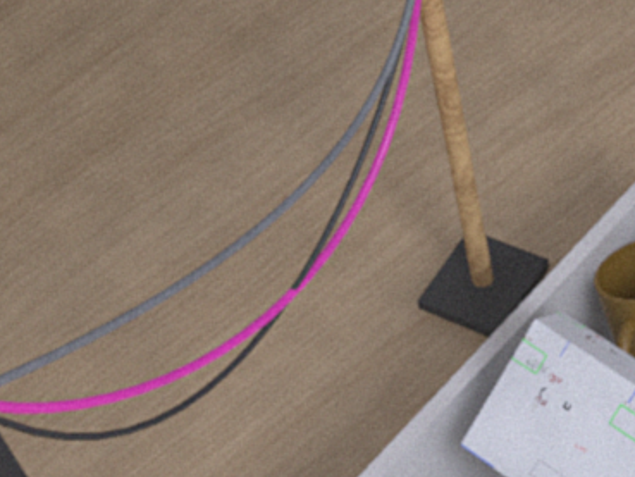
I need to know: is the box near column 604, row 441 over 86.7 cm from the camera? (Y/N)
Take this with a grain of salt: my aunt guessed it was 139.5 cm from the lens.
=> Y
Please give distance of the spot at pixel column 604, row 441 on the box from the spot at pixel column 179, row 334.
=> 44.1 cm
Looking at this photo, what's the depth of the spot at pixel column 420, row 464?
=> 121.3 cm
